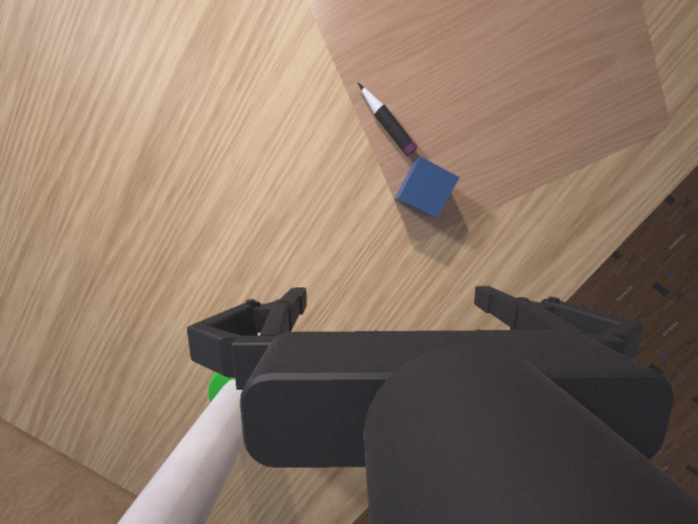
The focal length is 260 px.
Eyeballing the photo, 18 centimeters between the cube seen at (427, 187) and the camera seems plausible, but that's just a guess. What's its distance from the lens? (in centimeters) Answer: About 23.7 centimeters.
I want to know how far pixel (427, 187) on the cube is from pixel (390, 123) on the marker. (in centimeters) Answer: About 7.5 centimeters.
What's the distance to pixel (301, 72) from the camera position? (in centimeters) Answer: About 26 centimeters.
